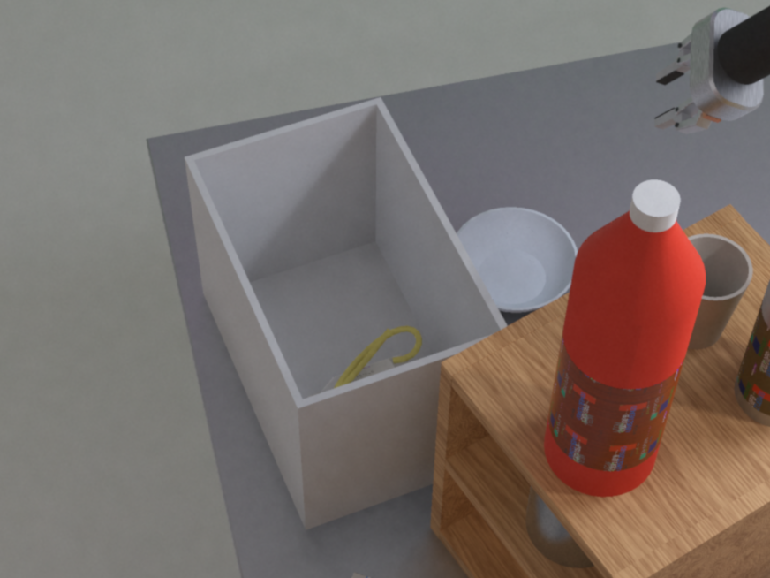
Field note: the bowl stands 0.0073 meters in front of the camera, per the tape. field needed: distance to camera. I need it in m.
About 1.763 meters, going by the photo. Is 0.0073 meters a typo?

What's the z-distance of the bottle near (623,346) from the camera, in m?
1.11 meters

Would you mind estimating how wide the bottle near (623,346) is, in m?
0.086 meters

